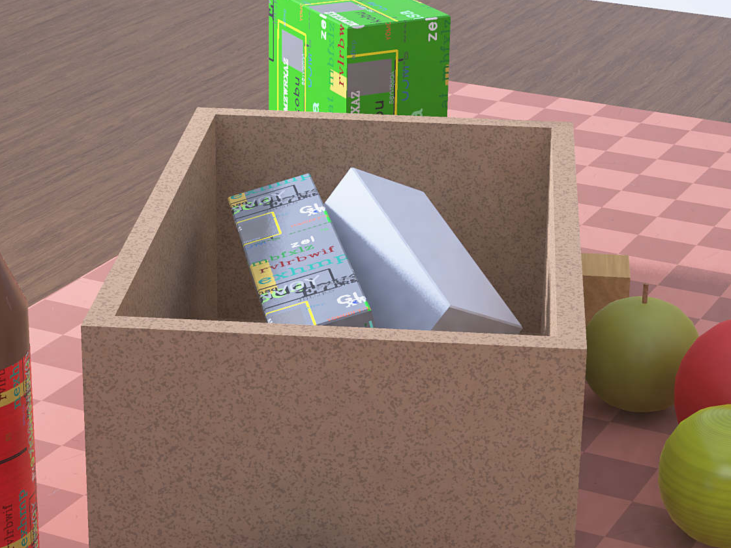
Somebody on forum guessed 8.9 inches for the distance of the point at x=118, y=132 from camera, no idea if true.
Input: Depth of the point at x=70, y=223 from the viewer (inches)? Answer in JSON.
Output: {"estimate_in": 152.2}
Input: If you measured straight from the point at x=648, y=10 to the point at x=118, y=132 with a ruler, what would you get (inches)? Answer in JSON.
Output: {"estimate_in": 68.8}
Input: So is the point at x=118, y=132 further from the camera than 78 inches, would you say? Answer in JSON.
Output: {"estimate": true}
